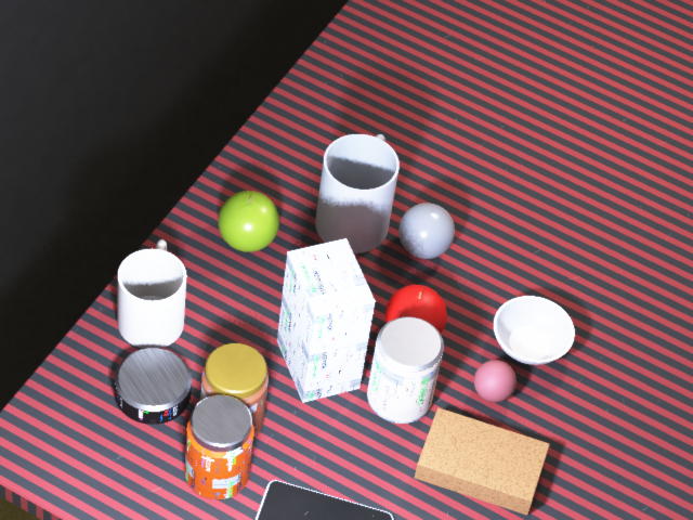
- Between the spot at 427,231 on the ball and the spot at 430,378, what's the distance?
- Roughly 0.23 m.
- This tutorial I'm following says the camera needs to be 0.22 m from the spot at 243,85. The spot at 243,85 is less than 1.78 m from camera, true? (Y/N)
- N
